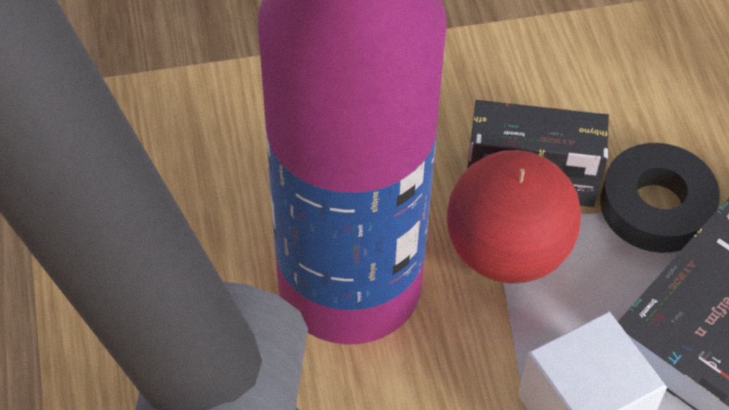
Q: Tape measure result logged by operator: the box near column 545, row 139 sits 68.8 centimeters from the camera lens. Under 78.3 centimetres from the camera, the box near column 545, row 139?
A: yes
